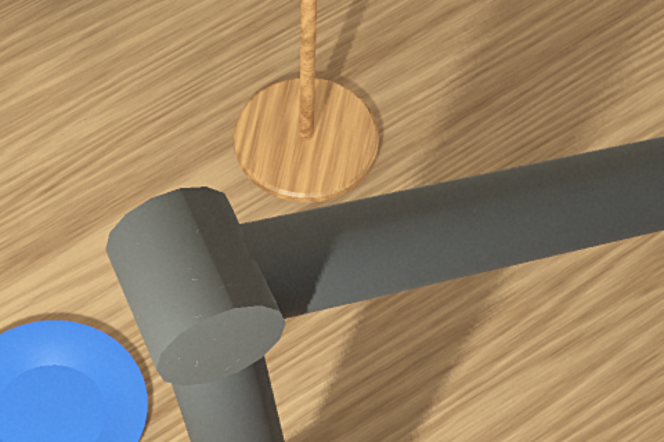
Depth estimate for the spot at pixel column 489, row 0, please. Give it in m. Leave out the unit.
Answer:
2.08
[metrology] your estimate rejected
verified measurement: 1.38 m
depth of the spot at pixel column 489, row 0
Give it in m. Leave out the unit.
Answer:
1.38
